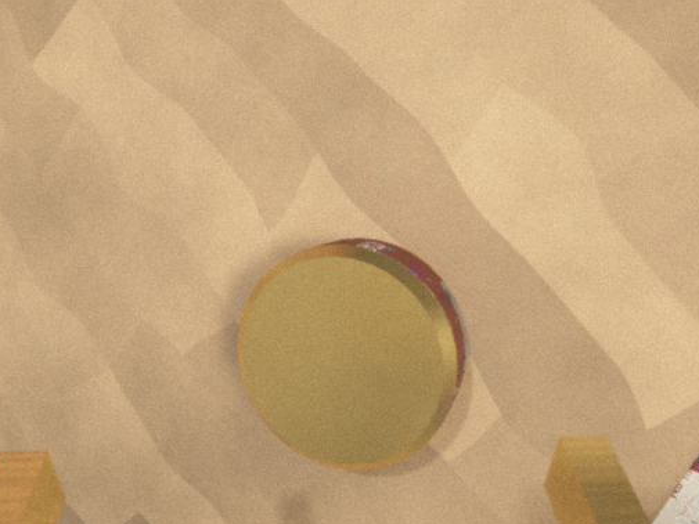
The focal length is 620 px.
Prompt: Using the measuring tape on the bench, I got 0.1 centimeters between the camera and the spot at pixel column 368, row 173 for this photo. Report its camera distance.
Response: It looks closer to 24.8 centimeters, so I'd double-check that 0.1 centimeters.

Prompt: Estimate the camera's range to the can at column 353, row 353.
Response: 22.2 centimeters

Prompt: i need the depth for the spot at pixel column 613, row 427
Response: 23.2 centimeters

